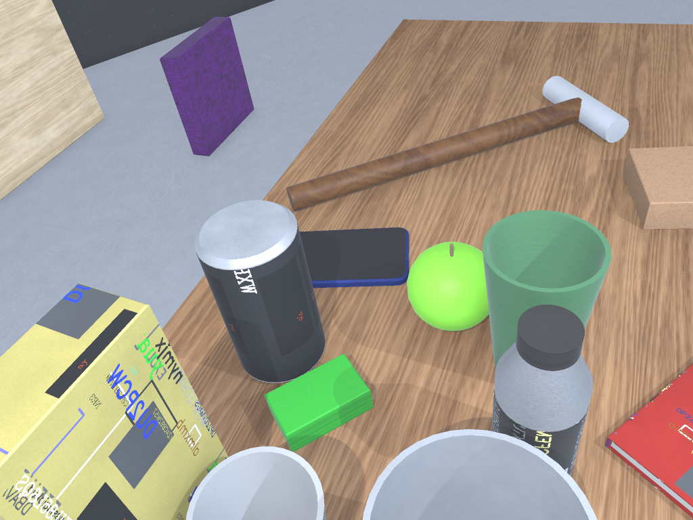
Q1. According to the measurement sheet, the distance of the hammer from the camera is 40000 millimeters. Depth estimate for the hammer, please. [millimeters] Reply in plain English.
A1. I think there's been a mix-up: it looks like 592 millimeters, not 40000 millimeters.

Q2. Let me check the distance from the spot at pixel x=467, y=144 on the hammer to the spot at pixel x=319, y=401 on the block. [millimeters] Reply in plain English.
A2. I'd say 325 millimeters.

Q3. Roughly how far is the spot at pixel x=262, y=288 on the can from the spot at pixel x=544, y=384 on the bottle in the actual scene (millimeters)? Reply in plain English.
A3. Close to 172 millimeters.

